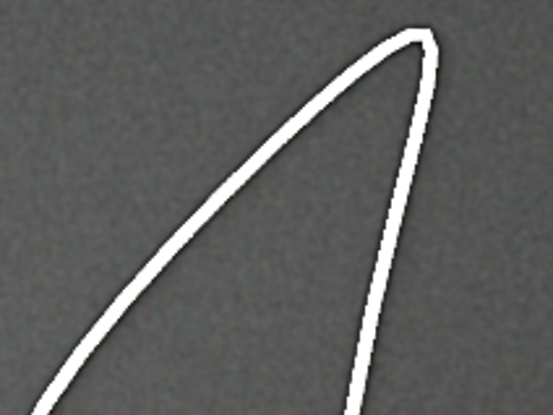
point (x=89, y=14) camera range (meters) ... 0.295
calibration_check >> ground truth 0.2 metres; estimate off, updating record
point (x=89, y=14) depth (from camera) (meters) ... 0.2
